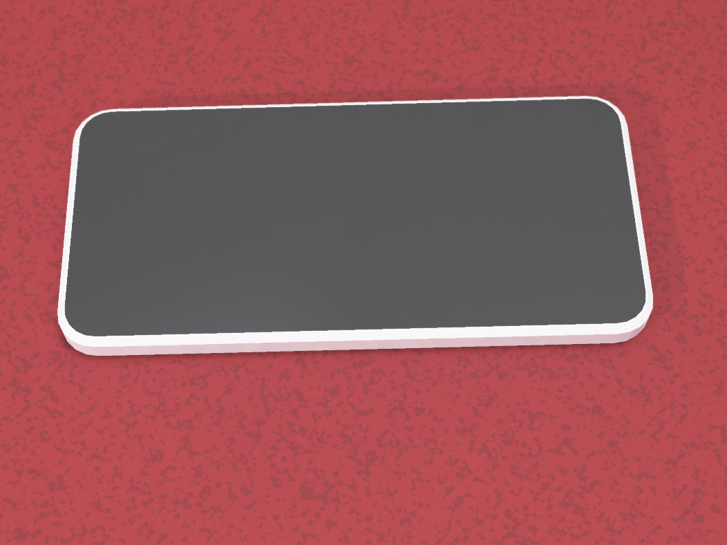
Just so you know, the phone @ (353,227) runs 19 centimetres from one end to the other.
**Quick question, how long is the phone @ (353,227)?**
It's 19 centimetres, as stated.

